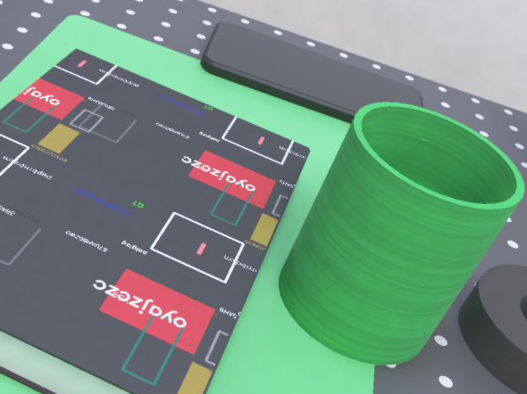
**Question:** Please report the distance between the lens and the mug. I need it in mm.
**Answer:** 294 mm

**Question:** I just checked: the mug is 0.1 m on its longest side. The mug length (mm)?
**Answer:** 100 mm

